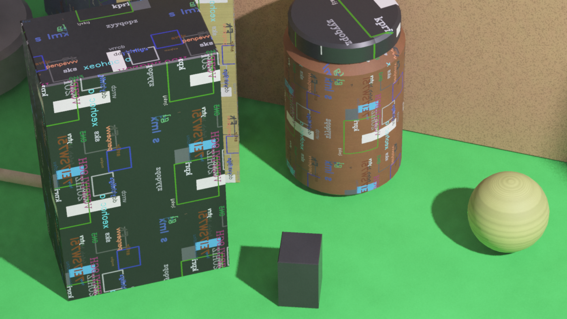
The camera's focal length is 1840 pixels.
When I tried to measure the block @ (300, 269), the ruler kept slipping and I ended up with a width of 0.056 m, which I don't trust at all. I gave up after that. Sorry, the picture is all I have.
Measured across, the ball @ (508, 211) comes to 0.048 m.
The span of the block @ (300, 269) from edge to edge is 0.026 m.
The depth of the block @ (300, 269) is 1.072 m.
